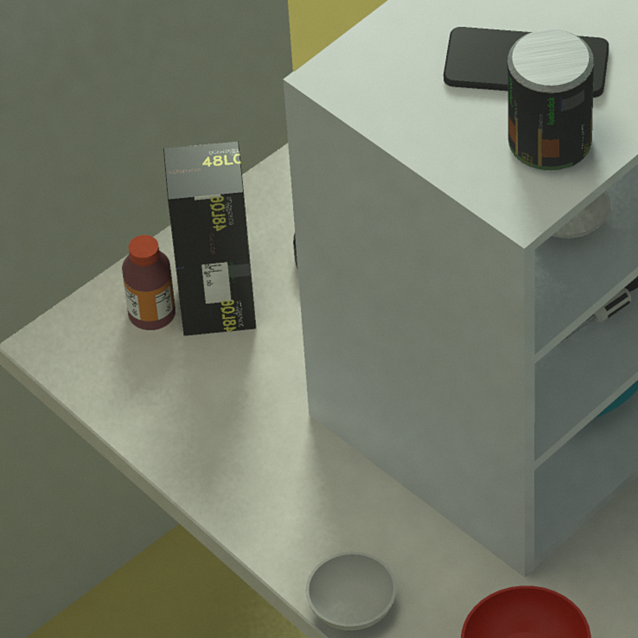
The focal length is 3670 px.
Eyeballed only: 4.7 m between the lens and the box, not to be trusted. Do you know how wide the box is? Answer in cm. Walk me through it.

Distance ≈ 361.5 cm
Edge pixels: (172, 242), (247, 234)
Apparent size = √((247 − 172)² + (242 − 234)²) = 75 px
Physical size = distance × apparent size ÷ focal length = 361.5 × 75 ÷ 3670 = 7.4 cm
